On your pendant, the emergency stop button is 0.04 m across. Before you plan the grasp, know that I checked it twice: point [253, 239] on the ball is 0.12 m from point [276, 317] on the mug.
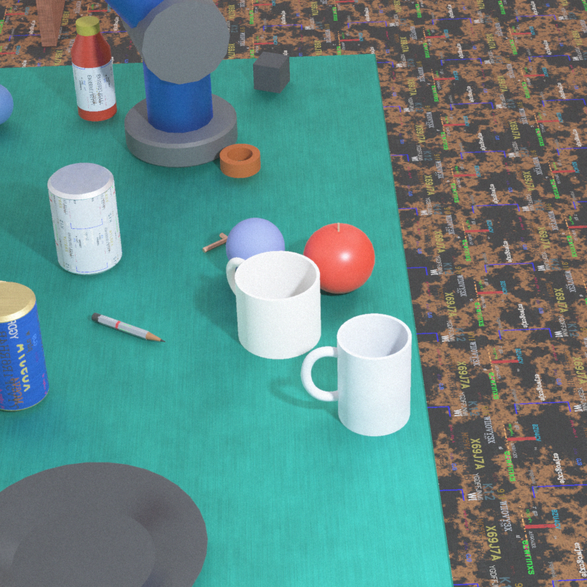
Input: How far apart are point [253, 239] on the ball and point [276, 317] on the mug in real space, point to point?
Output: 0.12 m
